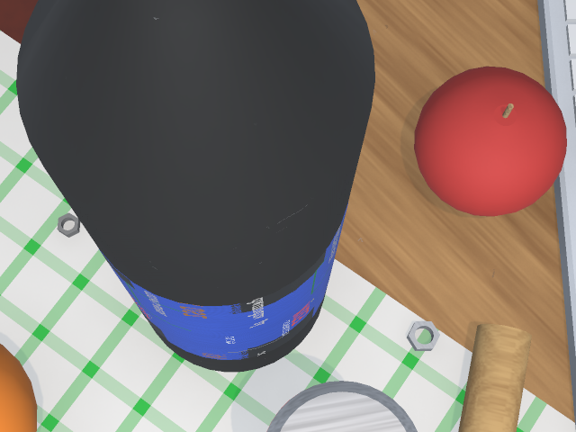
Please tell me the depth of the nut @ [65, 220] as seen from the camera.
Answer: 466 millimeters
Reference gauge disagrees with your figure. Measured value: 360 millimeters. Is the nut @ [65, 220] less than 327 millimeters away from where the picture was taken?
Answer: no
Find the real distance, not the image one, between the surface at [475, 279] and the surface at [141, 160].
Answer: 221 millimeters
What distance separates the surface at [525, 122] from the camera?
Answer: 325 millimeters
